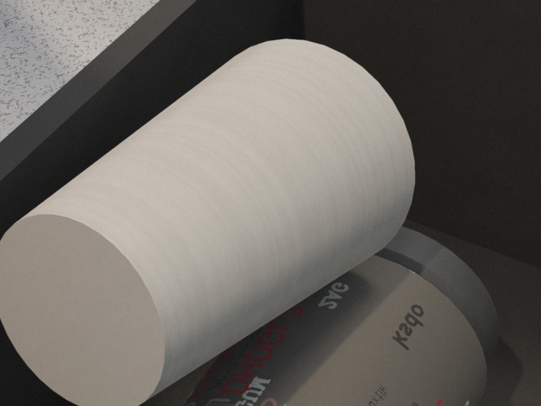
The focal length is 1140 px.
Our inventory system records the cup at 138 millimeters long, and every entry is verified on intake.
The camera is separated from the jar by 356 millimeters.
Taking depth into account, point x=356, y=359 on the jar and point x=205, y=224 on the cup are 94 millimeters apart.
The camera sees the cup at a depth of 289 millimeters.
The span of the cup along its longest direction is 138 millimeters.
